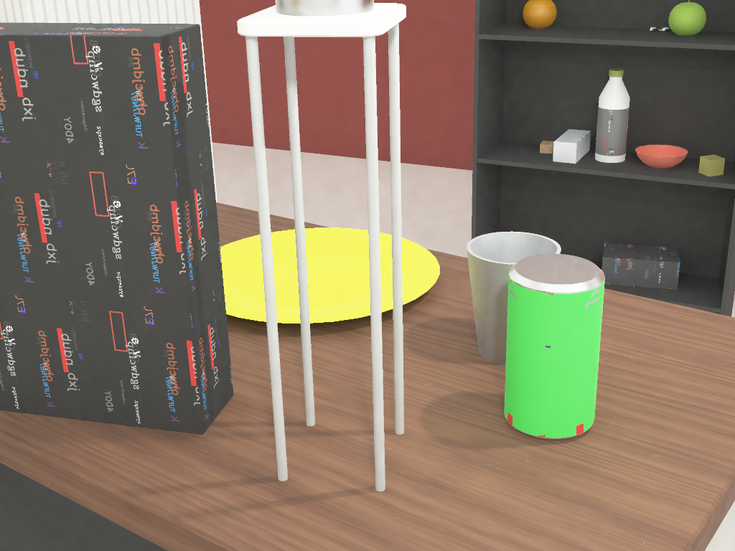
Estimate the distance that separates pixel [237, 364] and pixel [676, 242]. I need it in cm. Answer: about 156.5 cm
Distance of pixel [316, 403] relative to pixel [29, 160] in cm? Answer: about 27.7 cm
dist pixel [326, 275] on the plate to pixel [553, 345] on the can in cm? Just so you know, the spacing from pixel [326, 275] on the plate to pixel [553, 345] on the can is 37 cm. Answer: 37 cm
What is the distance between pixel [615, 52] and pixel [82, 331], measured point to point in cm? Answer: about 163.3 cm
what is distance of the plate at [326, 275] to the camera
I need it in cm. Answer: about 97 cm
